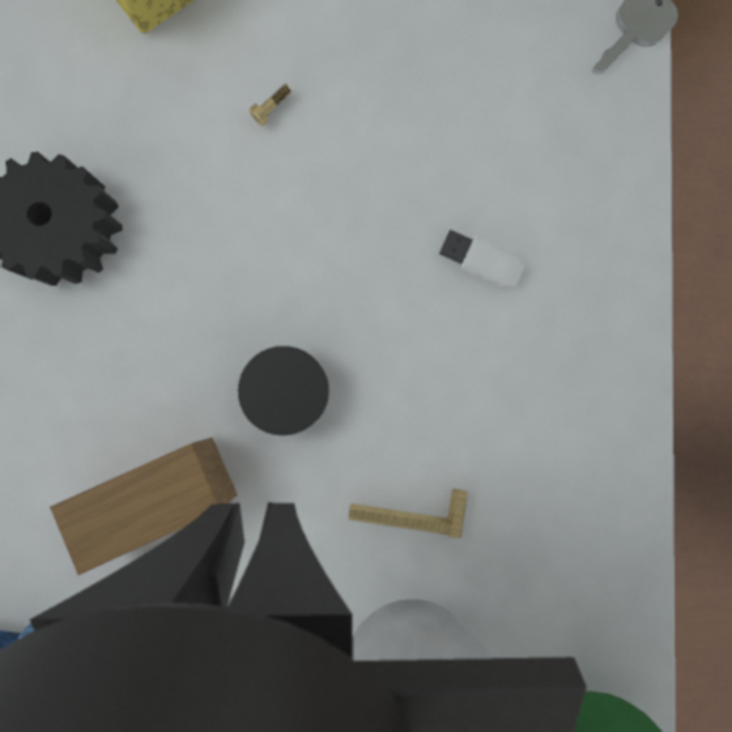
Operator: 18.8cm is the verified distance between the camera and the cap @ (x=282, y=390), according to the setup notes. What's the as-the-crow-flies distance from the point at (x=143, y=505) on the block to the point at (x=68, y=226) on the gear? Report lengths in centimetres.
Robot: I get 10.7cm.
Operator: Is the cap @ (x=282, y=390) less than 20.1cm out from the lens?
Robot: Yes
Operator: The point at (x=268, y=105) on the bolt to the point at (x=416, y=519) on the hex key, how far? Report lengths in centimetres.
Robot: It comes to 17.6cm.
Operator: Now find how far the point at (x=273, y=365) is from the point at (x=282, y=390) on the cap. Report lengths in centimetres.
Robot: Straight line: 1cm.
